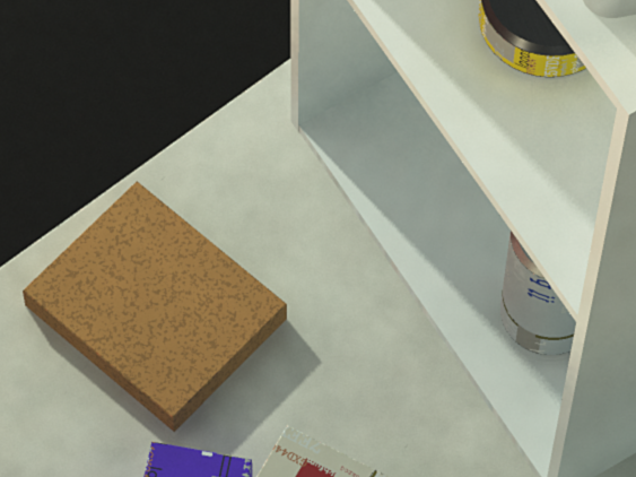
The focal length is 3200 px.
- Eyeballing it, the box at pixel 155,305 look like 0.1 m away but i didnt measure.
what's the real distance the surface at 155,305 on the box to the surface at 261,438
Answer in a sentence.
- In the real scene, the surface at 155,305 on the box and the surface at 261,438 are separated by 0.1 m, point to point.
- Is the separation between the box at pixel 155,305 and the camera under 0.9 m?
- nope
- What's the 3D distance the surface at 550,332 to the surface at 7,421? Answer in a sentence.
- The distance from the surface at 550,332 to the surface at 7,421 is 0.4 m.
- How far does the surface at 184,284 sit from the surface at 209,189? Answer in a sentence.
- A straight line from the surface at 209,189 to the surface at 184,284 would be 0.1 m long.
